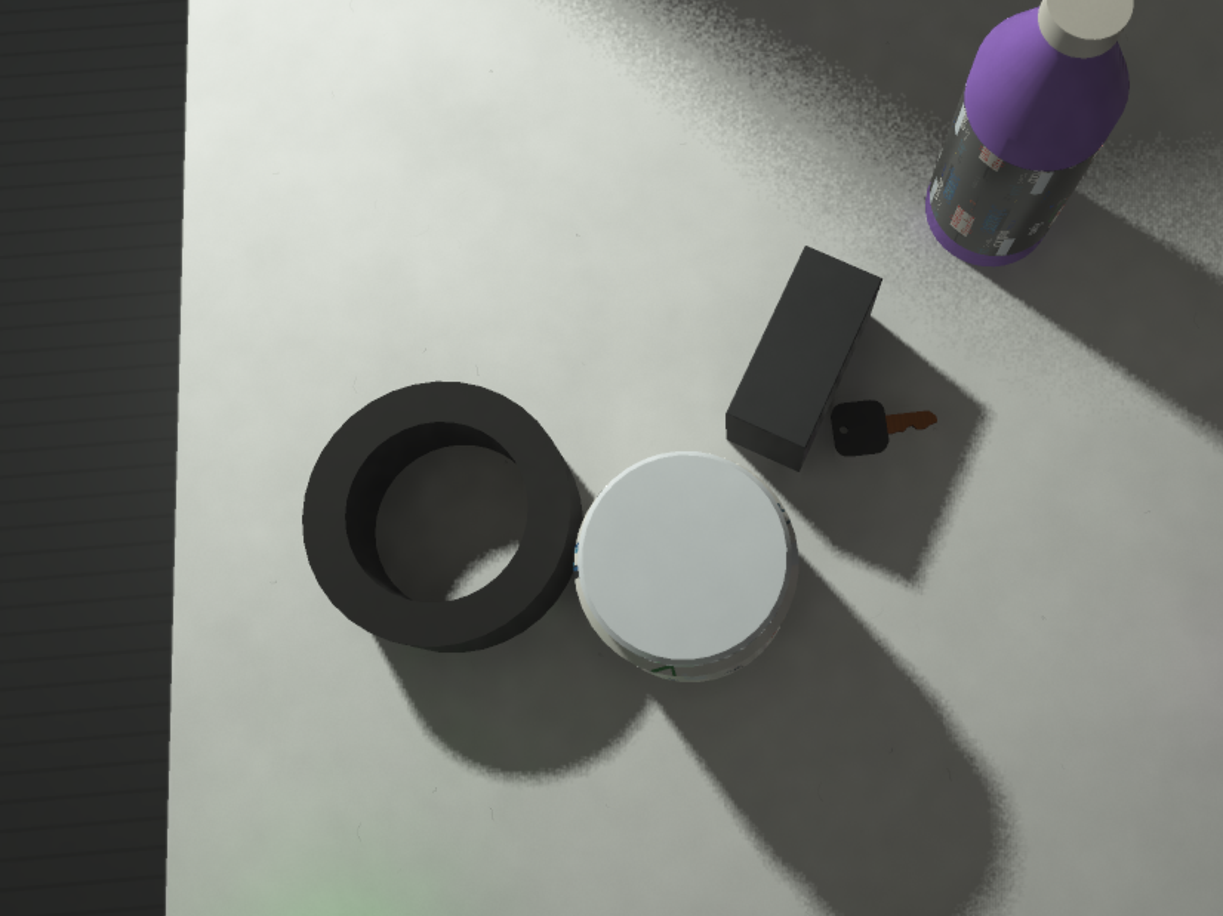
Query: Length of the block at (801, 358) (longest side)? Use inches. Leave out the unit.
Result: 3.6
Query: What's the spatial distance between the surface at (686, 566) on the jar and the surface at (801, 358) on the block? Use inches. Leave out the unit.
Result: 4.4
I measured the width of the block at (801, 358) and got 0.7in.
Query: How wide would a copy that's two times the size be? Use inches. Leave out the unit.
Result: 1.4
